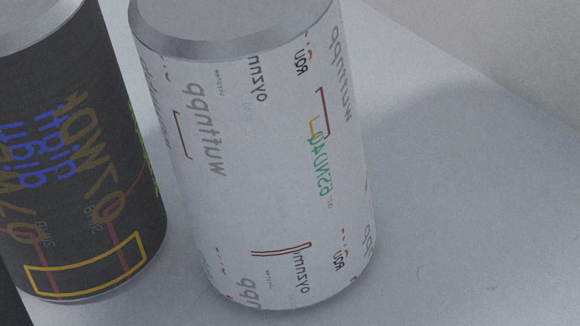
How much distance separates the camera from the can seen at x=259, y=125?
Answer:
0.362 metres.
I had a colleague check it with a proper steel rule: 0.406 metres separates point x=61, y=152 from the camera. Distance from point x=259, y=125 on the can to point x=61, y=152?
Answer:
0.077 metres.
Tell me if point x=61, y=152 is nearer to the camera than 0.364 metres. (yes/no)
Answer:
No.
